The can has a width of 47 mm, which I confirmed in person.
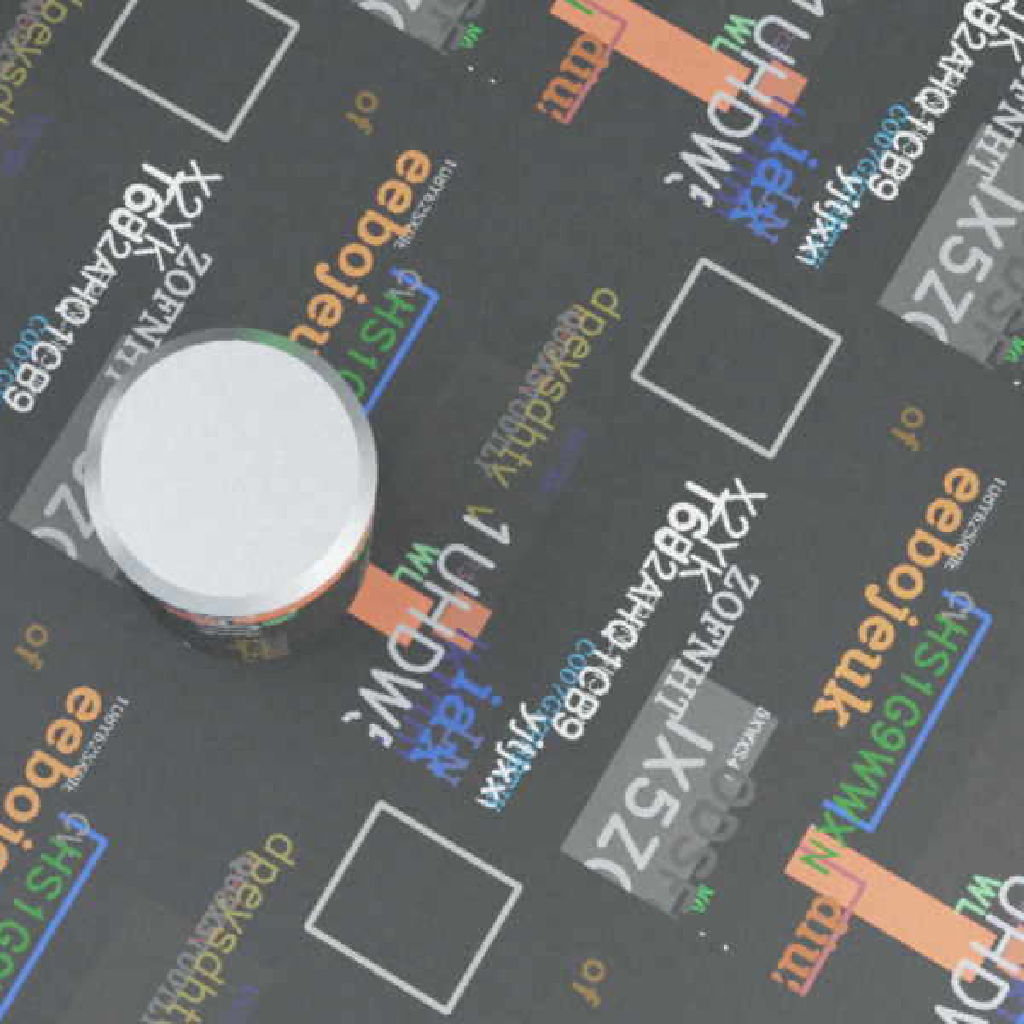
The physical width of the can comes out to 47 mm.
